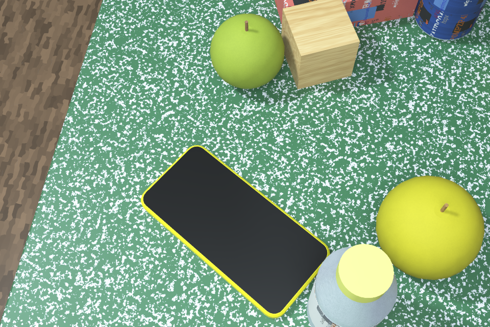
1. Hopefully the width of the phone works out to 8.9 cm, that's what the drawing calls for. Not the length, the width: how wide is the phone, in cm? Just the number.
6.8
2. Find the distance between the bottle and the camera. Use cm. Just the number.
31.8
